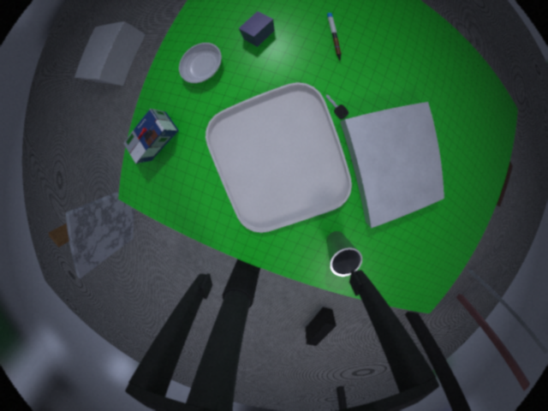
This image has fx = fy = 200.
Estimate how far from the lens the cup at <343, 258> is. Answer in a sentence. It's about 41 cm away.
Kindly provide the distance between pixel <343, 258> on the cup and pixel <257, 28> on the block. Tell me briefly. Estimated: 52.3 cm.
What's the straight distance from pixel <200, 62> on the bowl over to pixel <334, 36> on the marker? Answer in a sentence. That's roughly 30.5 cm.
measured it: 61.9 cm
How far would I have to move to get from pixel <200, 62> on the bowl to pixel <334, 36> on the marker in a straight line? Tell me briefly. According to the information above, 61.9 cm.
